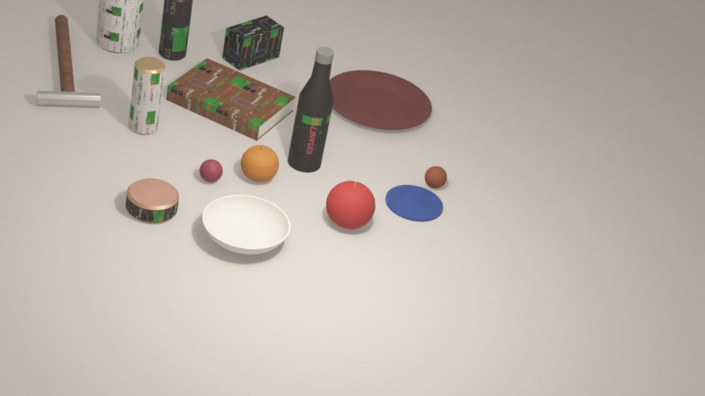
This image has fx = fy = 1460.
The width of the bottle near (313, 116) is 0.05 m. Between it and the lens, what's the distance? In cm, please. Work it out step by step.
Actual size = 5.0 cm, as given
Edge pixels: (297, 106), (331, 112)
Size in the image = sqrt((331 - 297)**2 + (112 - 106)**2) = 35 px
Distance from the camera = focal length * actual size / size in the image = 1460 * 5.0 / 35 = 208.6 cm
